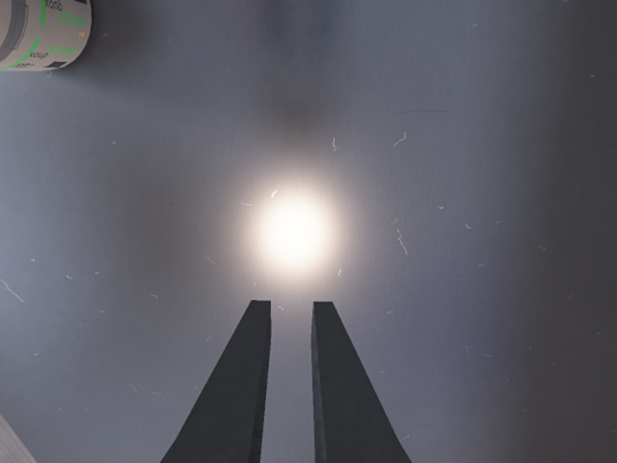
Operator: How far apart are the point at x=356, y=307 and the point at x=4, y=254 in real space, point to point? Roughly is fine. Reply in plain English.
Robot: They're about 11 inches apart.
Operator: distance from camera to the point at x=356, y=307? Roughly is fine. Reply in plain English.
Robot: The depth is 12 inches.
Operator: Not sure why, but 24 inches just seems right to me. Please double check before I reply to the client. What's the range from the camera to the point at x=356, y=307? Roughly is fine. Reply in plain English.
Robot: Approximately 12 inches.
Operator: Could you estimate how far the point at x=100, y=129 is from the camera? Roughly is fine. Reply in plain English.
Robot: Around 9 inches.
